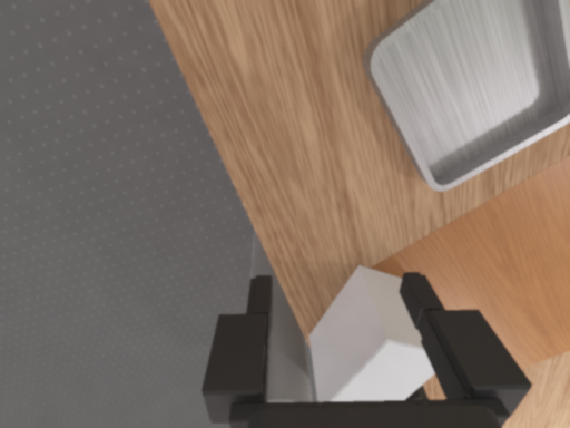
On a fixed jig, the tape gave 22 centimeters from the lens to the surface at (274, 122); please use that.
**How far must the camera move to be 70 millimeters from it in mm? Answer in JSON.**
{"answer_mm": 150}

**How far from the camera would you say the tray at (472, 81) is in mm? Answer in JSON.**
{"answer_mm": 208}

